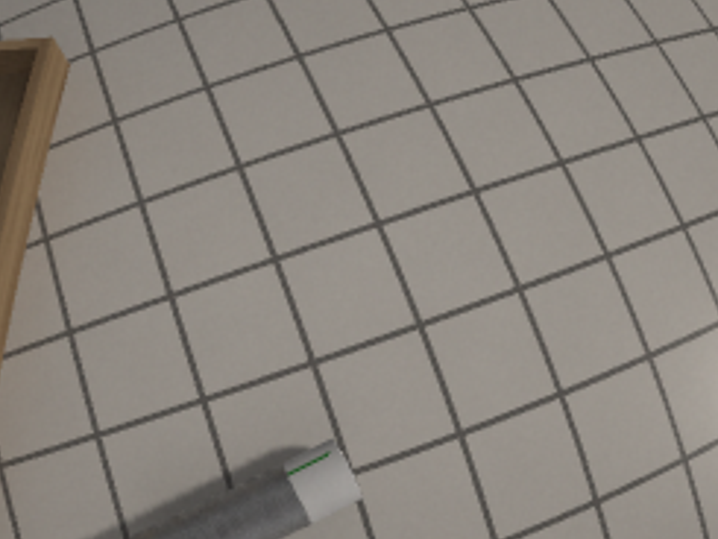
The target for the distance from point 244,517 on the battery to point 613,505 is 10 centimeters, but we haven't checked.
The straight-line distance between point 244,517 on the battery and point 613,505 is 12.5 centimeters.
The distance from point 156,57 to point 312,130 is 7.2 centimeters.
